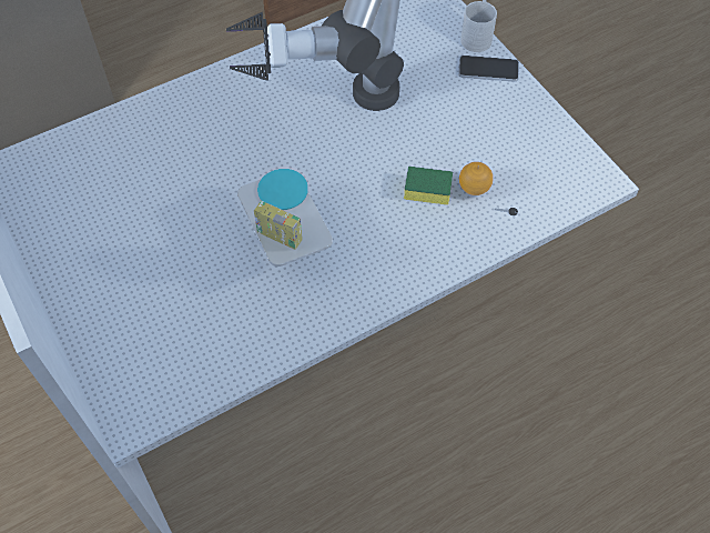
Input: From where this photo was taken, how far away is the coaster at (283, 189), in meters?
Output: 1.8 metres
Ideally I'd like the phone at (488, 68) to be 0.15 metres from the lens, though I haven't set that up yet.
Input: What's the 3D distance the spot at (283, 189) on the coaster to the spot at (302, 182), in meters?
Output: 0.04 metres
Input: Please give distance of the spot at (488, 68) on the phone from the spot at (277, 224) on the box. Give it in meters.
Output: 0.74 metres
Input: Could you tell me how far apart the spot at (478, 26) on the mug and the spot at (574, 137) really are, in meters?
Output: 0.35 metres
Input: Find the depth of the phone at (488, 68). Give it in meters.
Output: 2.1 metres
